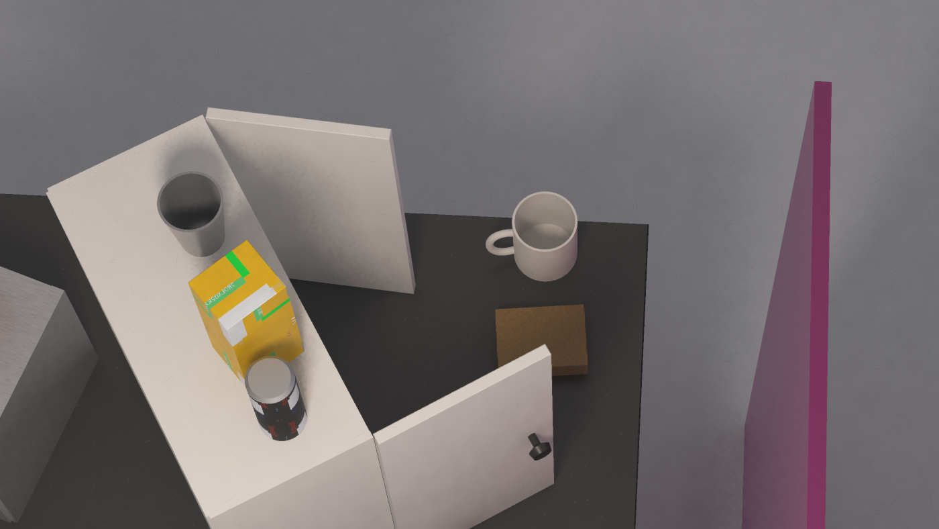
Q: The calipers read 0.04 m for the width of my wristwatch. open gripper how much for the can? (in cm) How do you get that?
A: Distance from the camera: about 259.9 cm
Edge pixels: (253, 406), (299, 390)
Span in pixels = sqrt((299 - 253)^2 + (406 - 390)^2) = 49 px
Focal length: about 2480 px
Real span = distance from the camera * span in pixels / focal length = 259.9 * 49 / 2480 = 5.1 cm
